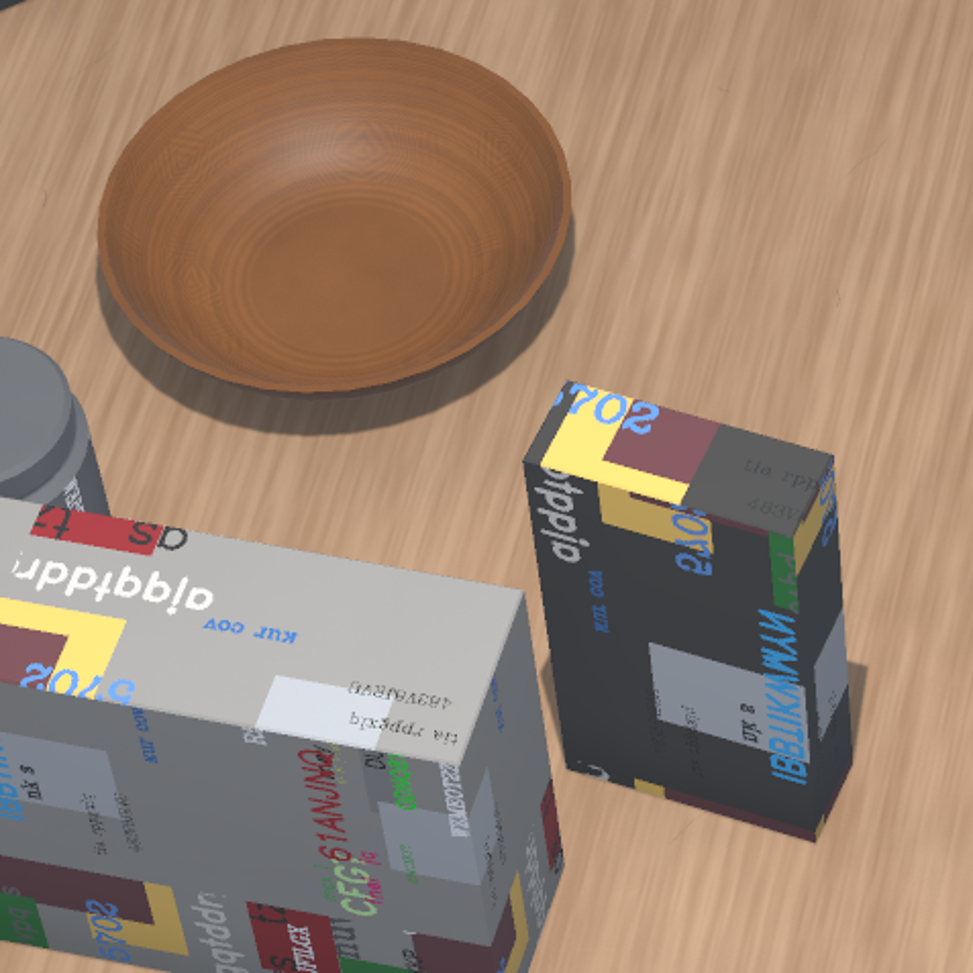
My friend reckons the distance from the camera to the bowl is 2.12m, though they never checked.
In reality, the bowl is 0.17m wide.
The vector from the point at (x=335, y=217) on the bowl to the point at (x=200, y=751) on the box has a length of 0.35m.
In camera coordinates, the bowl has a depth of 1.76m.
